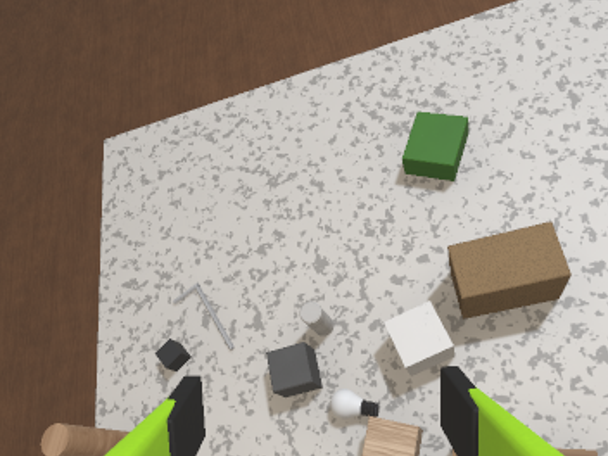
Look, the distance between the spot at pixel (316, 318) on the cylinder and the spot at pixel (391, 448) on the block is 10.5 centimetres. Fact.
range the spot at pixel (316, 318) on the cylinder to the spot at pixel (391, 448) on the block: 10.5 centimetres
